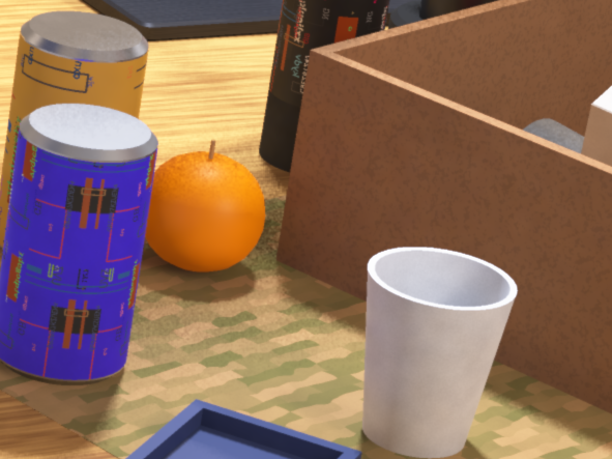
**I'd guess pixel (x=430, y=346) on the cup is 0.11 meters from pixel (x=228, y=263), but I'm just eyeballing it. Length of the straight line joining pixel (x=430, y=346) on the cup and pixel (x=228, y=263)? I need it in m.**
0.21 meters

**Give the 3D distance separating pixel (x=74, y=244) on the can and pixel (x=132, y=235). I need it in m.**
0.03 meters

